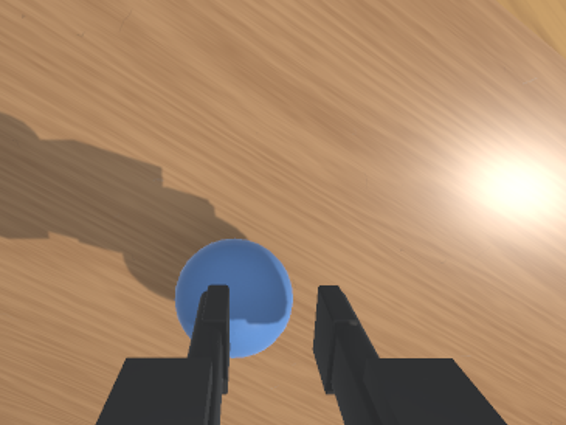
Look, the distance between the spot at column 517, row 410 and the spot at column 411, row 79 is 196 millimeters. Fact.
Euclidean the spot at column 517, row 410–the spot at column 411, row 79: 196 millimeters
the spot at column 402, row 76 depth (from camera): 151 millimeters
